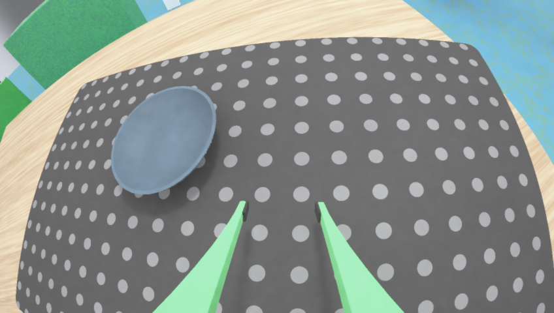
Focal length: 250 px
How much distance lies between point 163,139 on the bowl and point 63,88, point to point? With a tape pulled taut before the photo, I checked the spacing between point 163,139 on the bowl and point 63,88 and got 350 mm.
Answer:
350 mm
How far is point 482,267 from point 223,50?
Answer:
About 344 mm
